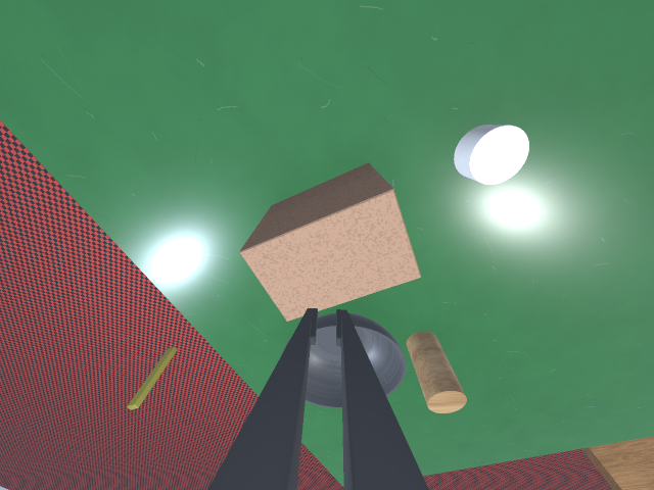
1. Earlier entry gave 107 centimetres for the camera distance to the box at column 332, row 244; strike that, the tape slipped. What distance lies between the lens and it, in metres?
That's 0.151 metres.
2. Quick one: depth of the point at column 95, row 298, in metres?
Close to 1.368 metres.
